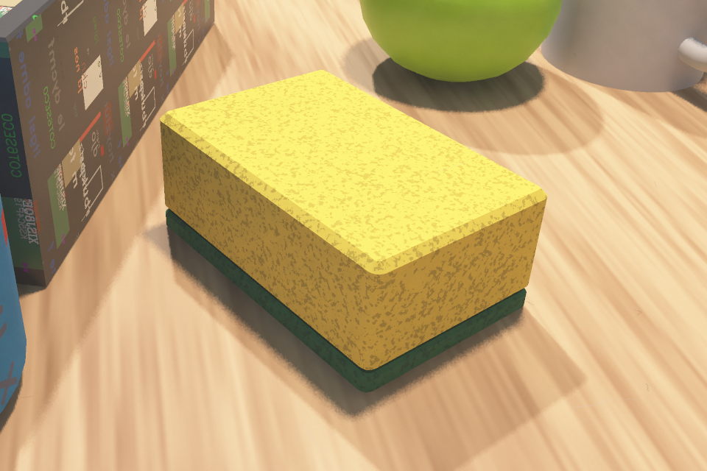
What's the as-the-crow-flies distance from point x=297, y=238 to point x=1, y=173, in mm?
75 mm

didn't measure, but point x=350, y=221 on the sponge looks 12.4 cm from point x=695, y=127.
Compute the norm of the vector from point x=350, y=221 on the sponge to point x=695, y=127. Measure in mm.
199 mm

